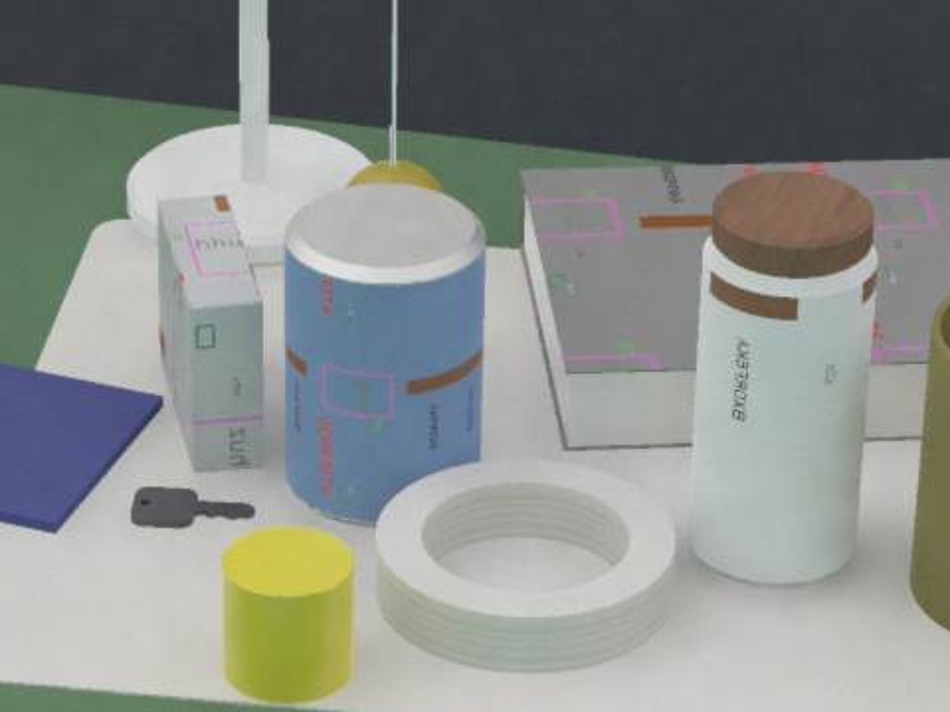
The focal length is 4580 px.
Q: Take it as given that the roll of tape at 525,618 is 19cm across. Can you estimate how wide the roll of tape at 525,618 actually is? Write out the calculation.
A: Actual span = 19.0 cm (as stated)
There's nothing to calculate: the width is 19.0 cm.
